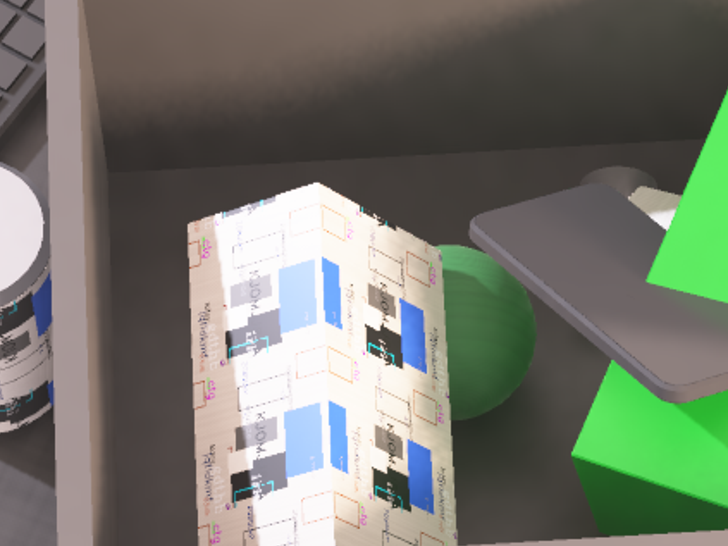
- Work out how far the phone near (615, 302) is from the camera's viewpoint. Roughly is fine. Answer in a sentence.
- The camera sees the phone near (615, 302) at a depth of 1.9 metres.
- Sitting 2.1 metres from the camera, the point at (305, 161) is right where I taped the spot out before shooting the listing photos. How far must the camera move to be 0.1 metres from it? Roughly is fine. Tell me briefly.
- That comes to 2 metres.
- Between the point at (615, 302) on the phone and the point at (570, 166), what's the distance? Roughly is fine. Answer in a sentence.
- The direct distance between the point at (615, 302) on the phone and the point at (570, 166) works out to 0.2 metres.
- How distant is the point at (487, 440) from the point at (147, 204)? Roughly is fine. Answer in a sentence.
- The straight-line distance between the point at (147, 204) and the point at (487, 440) is 0.2 metres.
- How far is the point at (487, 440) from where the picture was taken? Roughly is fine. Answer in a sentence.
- The point at (487, 440) has a depth from the camera of 2 metres.
